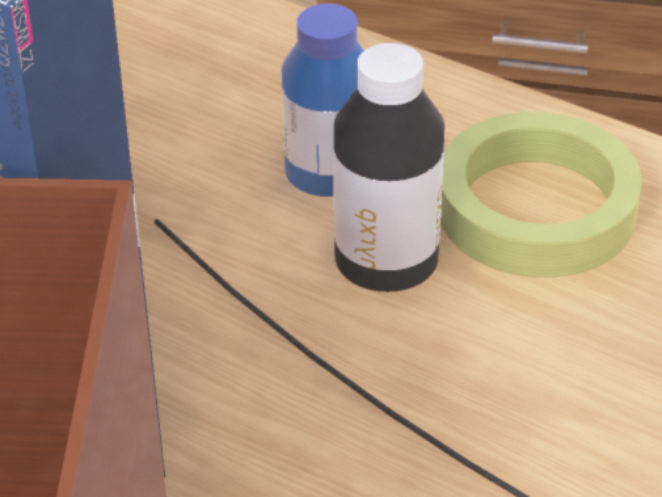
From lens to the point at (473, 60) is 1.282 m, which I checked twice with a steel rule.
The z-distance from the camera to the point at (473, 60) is 1.282 m.
